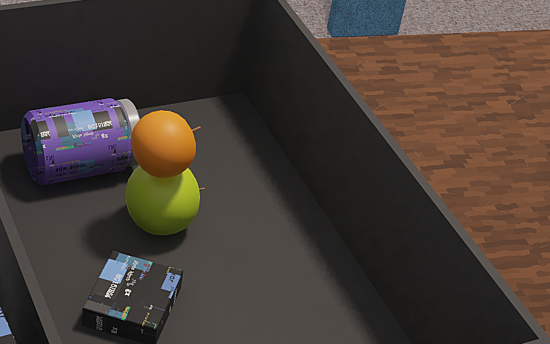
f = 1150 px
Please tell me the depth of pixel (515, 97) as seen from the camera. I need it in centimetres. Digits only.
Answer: 154.7
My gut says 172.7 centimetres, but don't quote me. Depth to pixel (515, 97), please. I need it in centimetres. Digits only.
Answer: 154.7
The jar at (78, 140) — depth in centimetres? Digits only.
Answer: 124.2
